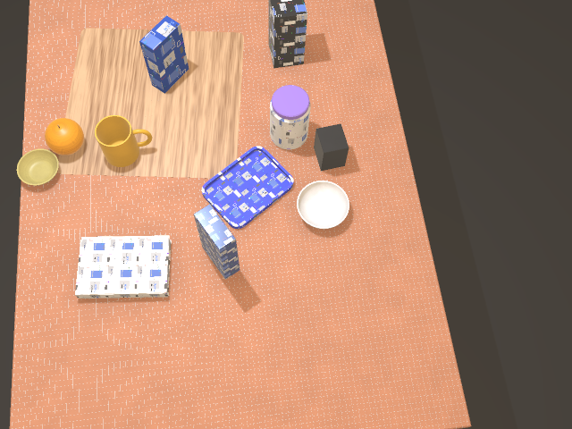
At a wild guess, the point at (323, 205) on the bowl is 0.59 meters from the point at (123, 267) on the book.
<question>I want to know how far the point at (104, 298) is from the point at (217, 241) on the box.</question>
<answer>0.31 meters</answer>
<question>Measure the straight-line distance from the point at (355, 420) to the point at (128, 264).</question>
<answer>0.55 meters</answer>
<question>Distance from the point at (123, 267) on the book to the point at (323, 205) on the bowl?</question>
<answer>0.45 meters</answer>
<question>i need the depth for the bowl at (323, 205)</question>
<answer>1.41 meters</answer>
